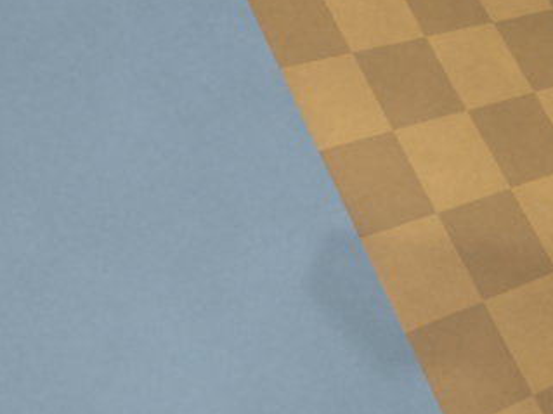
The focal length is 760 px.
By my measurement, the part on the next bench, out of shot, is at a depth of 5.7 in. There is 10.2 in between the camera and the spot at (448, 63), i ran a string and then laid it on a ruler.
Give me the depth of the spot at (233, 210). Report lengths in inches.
8.3 in
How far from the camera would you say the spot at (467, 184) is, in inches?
9.4 in
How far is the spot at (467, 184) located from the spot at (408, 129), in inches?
1 in
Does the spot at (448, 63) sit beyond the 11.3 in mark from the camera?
no
